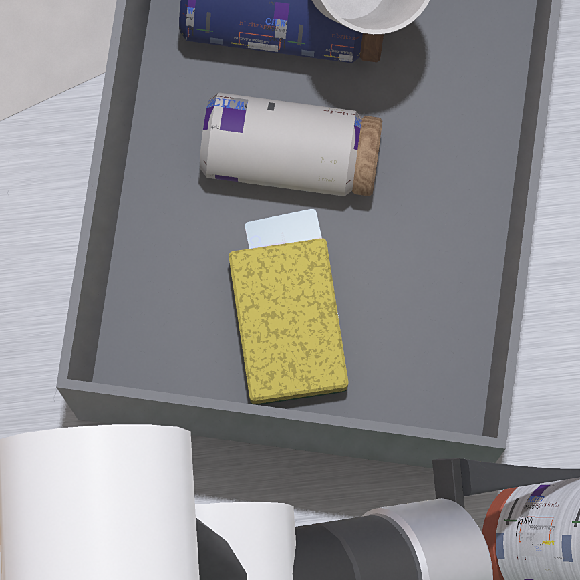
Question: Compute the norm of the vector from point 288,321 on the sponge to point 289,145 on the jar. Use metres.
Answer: 0.13m

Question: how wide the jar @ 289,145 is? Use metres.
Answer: 0.06m

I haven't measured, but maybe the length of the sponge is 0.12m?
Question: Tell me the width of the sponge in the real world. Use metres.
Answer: 0.07m

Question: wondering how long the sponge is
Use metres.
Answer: 0.11m

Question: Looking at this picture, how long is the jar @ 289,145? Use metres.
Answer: 0.13m

